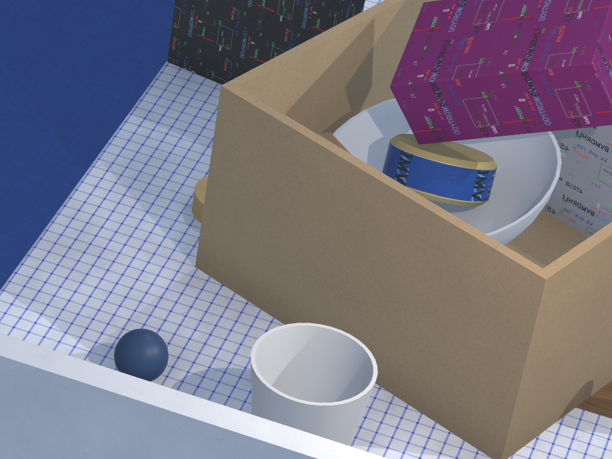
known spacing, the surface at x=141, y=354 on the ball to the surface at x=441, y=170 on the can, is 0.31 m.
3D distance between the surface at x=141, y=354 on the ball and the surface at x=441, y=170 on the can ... 0.31 m
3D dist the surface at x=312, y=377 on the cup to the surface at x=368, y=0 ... 0.7 m
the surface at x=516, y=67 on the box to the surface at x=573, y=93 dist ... 0.05 m
